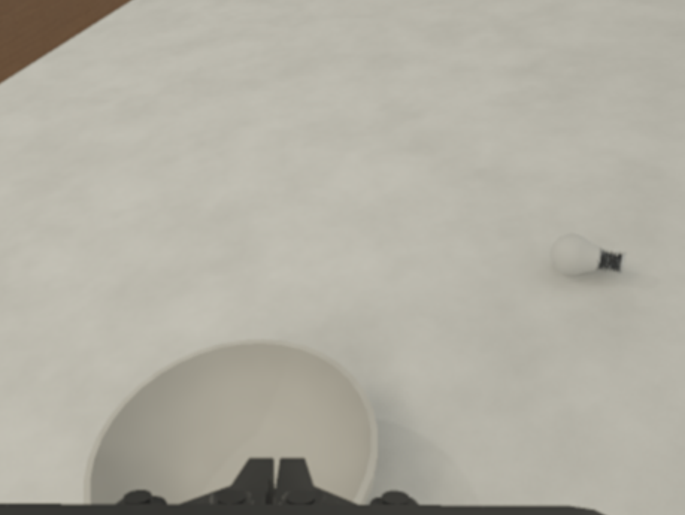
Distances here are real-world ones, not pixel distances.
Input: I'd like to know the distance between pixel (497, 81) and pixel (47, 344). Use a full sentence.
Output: The distance from pixel (497, 81) to pixel (47, 344) is 18.3 in.
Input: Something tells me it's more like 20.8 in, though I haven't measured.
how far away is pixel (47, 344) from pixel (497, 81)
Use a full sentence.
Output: Measured point to point, pixel (497, 81) and pixel (47, 344) are 18.3 in apart.
